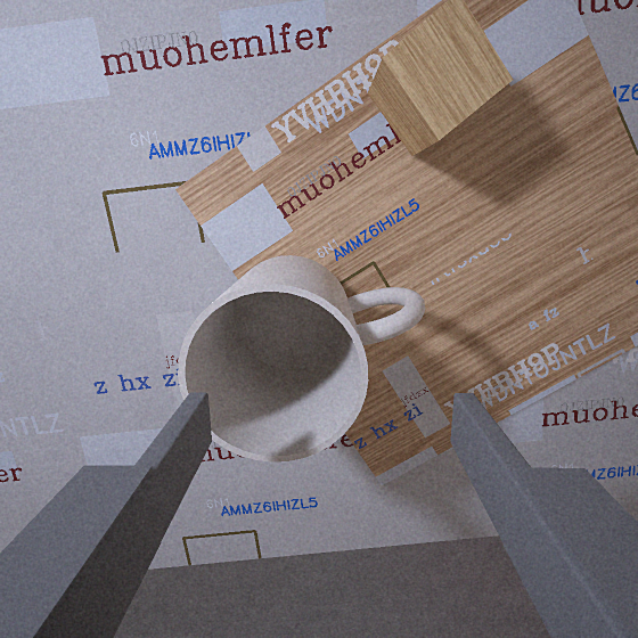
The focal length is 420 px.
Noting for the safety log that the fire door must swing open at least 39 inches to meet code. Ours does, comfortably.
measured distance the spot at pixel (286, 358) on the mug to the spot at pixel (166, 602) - 57.6 inches.
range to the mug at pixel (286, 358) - 11.3 inches.
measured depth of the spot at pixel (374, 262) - 10.8 inches.
